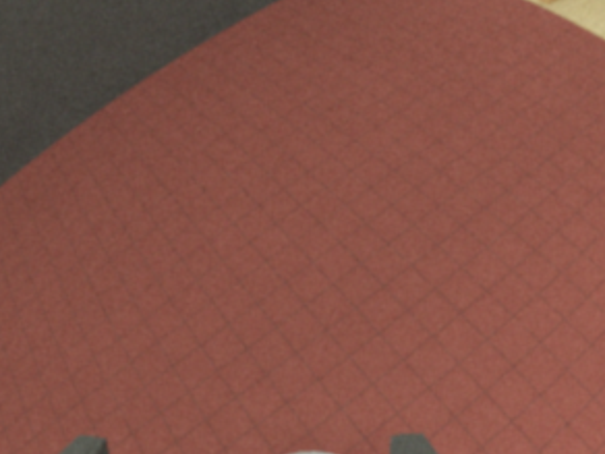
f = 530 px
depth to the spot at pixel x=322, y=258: 15.3 inches
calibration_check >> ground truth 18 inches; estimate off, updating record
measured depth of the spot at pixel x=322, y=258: 18 inches
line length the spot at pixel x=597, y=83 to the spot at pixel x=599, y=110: 1.9 inches
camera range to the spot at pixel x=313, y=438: 14.3 inches
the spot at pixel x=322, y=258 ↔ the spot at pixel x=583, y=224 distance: 9.2 inches
